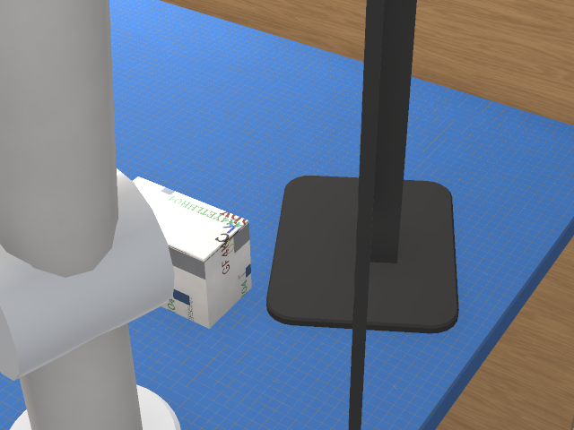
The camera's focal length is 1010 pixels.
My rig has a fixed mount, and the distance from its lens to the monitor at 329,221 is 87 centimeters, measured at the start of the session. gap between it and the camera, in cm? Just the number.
87
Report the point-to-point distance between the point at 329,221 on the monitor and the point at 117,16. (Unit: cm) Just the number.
48.1
